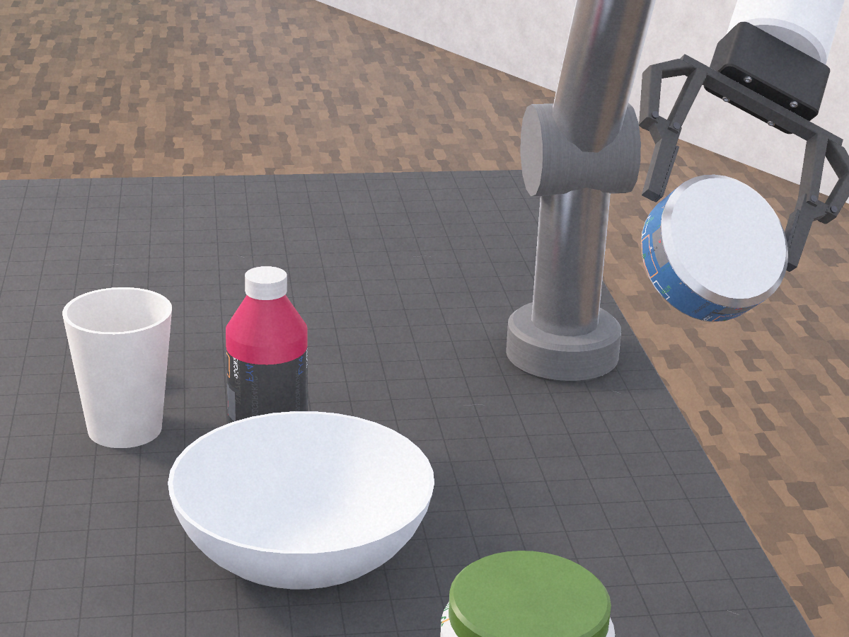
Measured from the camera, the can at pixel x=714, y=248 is 889 mm away.
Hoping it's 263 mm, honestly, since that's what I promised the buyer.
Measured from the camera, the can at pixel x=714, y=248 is 889 mm away.
